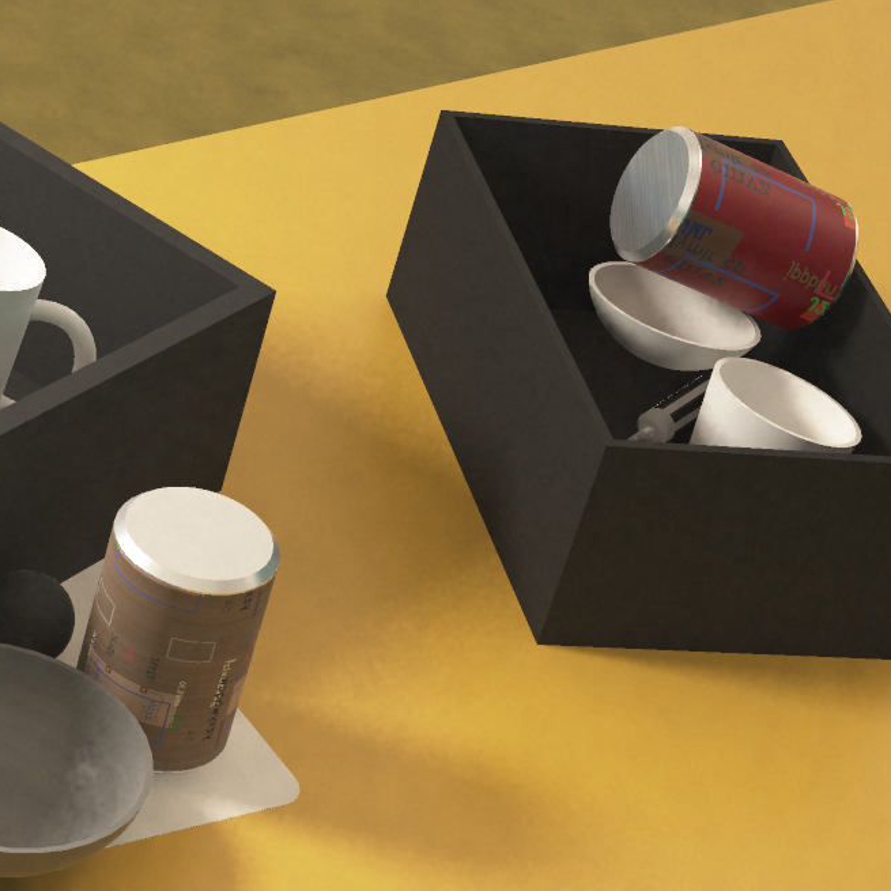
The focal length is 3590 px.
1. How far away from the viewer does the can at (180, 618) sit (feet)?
5 ft
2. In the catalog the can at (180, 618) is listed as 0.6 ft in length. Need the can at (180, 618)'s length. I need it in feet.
0.6 ft
